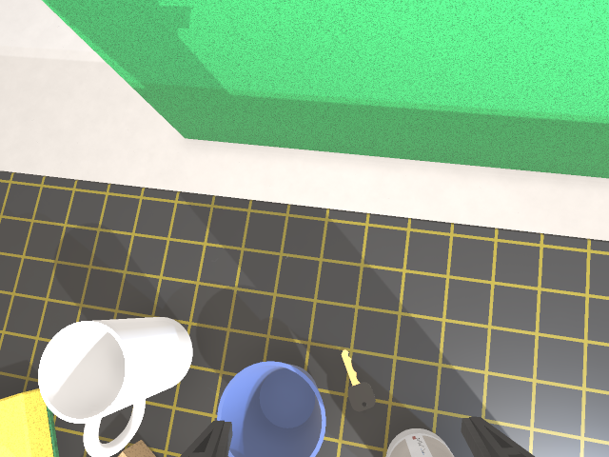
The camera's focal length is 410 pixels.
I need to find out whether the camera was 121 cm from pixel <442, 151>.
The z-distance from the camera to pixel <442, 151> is 106 cm.
